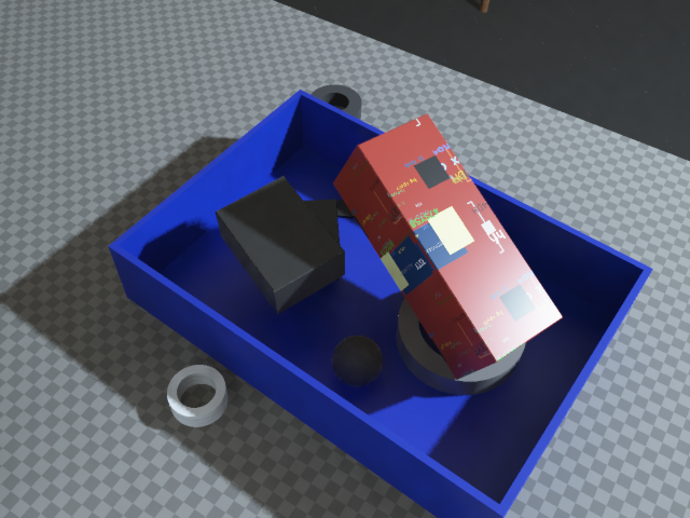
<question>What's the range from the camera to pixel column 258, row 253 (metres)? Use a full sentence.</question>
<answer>Pixel column 258, row 253 sits 0.6 m from the camera.</answer>
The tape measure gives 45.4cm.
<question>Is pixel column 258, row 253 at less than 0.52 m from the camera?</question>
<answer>Yep.</answer>
